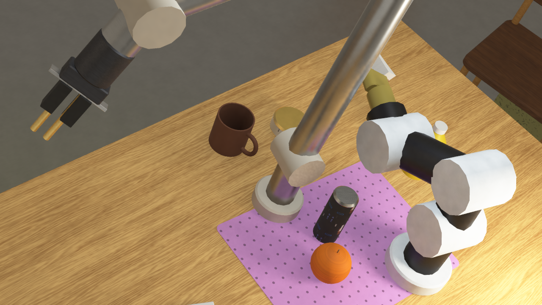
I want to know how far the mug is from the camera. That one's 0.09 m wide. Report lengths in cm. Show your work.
Physical span = 9.0 cm (given)
Edges: (211, 129), (251, 129)
Span in the image = 251 - 211 = 40 px
Focal length ≈ 870 px
Distance = focal length * physical span / span in the image = 870 * 9.0 / 40 = 195.8 cm
